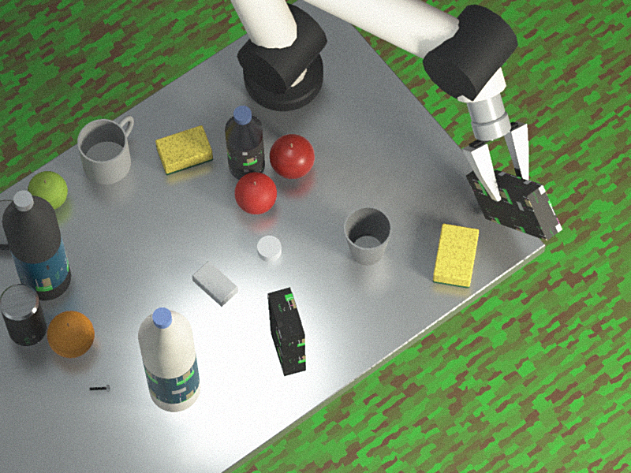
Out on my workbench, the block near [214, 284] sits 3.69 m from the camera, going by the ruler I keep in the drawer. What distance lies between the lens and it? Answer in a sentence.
The camera is 3.69 m from the block near [214, 284].
